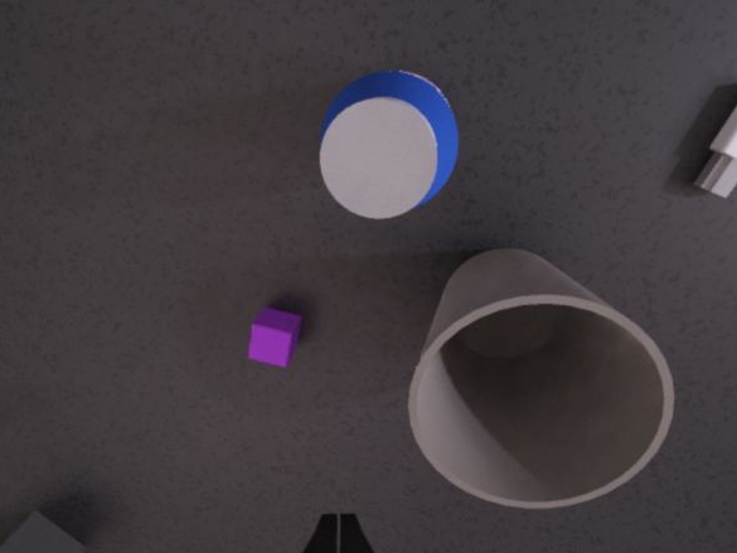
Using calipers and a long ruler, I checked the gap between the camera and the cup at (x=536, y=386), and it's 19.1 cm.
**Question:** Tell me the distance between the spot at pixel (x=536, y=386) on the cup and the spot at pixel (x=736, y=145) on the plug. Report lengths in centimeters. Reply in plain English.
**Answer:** I get 10.3 cm.

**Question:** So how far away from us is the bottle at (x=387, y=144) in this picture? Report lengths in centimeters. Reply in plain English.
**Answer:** 10.3 cm from the camera.

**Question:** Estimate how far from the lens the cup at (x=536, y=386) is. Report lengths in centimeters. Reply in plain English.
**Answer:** That's 19.1 cm.

